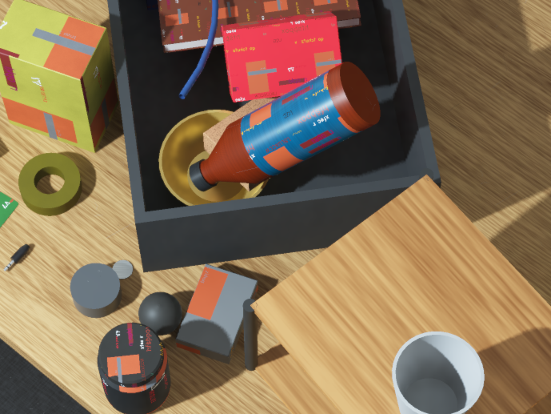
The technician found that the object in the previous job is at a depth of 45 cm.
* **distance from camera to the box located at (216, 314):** 168 cm
